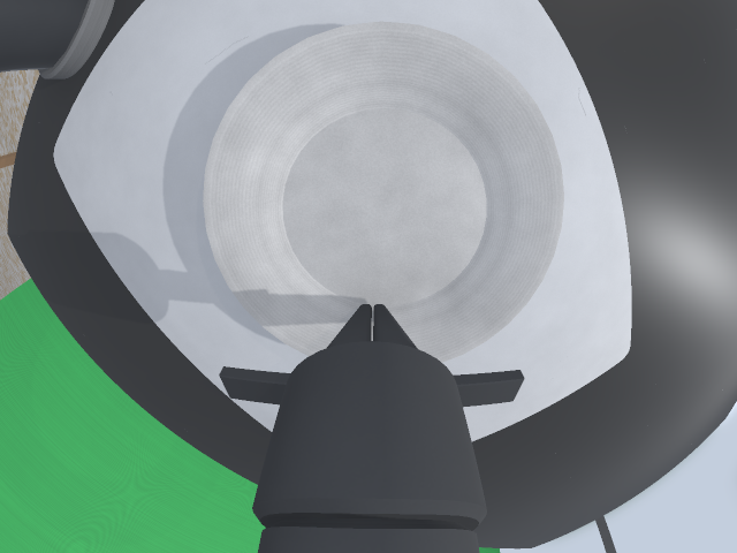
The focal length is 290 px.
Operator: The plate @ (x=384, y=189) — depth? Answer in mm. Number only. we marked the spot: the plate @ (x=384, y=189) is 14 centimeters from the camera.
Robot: 140
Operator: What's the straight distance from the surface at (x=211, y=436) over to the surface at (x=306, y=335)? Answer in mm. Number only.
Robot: 233
